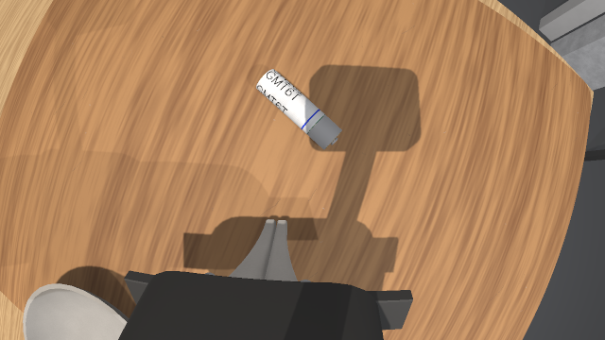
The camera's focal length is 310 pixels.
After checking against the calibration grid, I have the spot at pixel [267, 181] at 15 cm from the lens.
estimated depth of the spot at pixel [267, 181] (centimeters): 15
